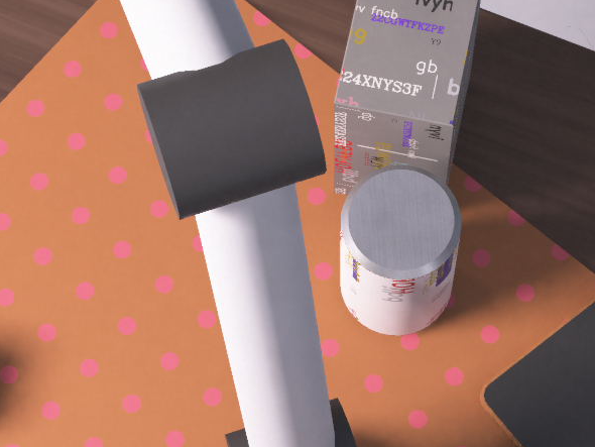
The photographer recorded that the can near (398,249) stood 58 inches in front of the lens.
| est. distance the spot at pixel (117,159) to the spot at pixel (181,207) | 21.4 inches |
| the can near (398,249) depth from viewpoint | 58 inches |
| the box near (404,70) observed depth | 58.1 inches |
